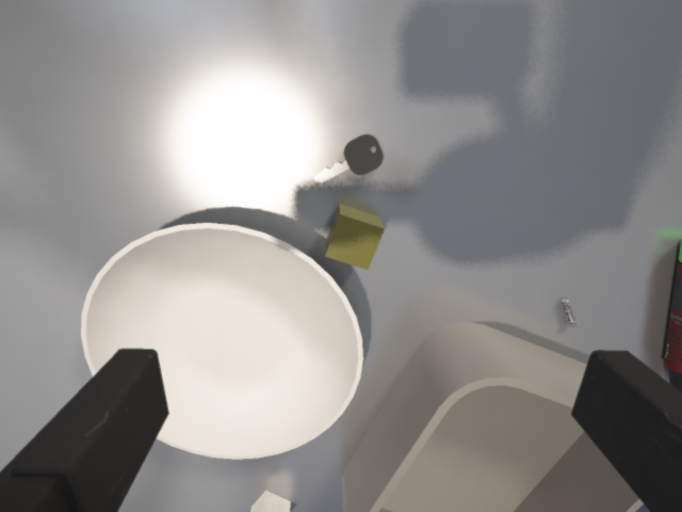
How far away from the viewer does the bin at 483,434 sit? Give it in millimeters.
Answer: 290
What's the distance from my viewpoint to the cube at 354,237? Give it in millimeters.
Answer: 204
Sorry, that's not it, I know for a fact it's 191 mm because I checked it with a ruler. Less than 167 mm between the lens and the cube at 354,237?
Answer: No.
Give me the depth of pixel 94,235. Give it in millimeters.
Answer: 213
